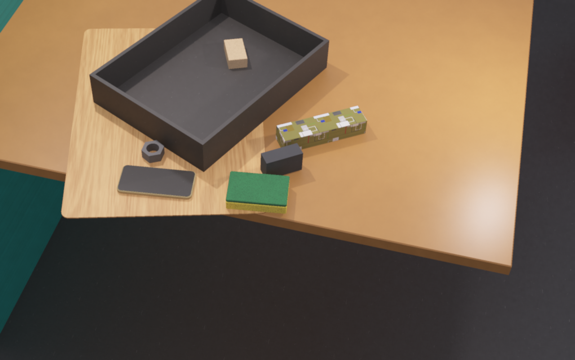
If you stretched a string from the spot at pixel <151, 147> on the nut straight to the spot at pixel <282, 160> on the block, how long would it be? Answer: 0.26 m
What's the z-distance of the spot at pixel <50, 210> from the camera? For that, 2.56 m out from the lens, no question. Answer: 2.56 m
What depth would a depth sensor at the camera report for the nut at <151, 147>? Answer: 1.81 m
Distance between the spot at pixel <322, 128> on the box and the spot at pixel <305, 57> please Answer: 0.18 m
